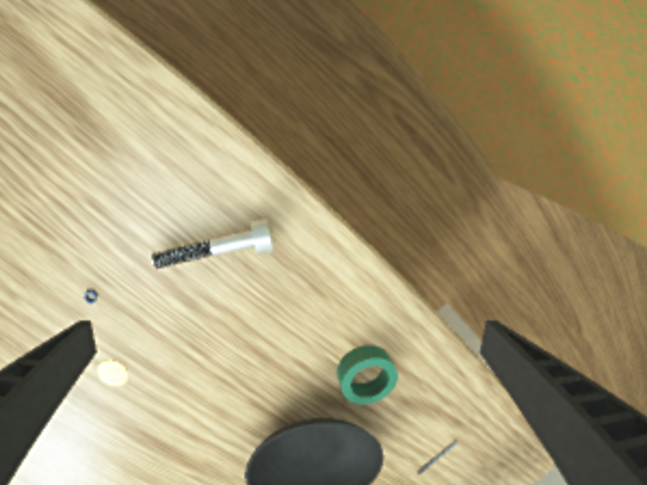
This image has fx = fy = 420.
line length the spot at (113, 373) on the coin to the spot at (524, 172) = 88 centimeters
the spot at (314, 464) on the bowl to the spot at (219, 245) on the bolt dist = 24 centimeters
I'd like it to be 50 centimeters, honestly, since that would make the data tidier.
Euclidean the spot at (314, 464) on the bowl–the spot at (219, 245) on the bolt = 24 centimeters
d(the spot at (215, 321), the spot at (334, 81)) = 72 centimeters
